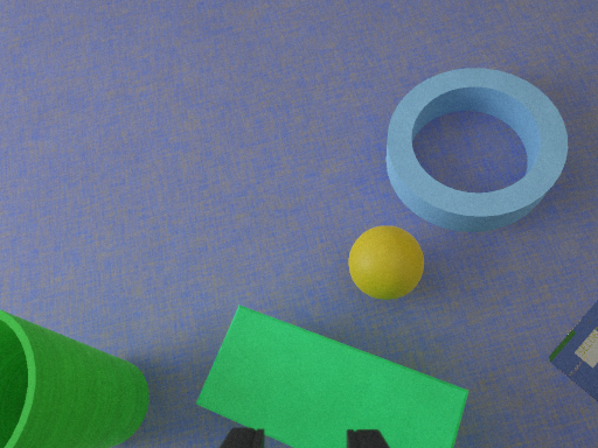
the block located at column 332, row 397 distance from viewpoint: 19.4 cm.
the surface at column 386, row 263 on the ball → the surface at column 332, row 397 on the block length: 7.4 cm.
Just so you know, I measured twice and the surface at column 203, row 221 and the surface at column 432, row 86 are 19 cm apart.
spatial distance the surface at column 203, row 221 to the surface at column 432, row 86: 19 cm.
